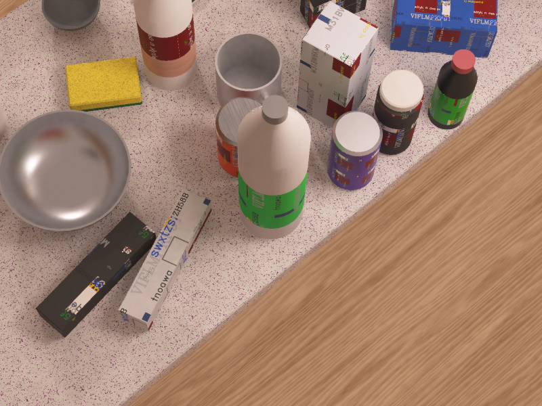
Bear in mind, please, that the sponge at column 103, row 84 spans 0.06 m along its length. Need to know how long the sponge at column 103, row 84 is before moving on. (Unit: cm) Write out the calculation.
Actual size = 6.0 cm (as stated)
No estimate is needed, so the answer is 6.0 cm.
